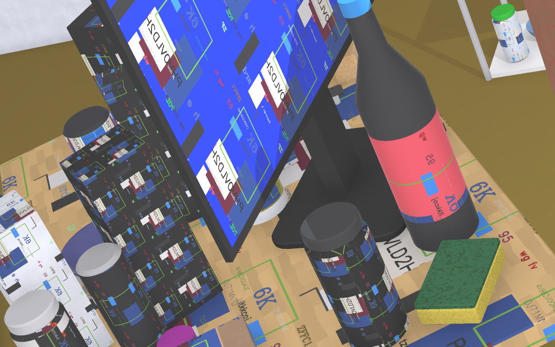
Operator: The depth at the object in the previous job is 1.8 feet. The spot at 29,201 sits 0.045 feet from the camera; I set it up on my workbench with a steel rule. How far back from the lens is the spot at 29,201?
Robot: That 0.045 feet doesn't fit this picture. I'd estimate 6.4 feet.
